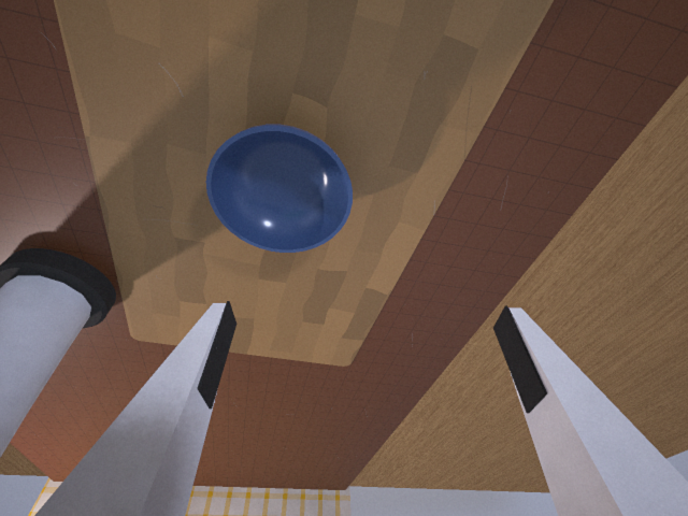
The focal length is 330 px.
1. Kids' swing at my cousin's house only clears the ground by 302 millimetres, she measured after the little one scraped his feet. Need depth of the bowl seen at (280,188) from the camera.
Approx. 248 millimetres
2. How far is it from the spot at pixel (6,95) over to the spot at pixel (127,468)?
Approx. 255 millimetres
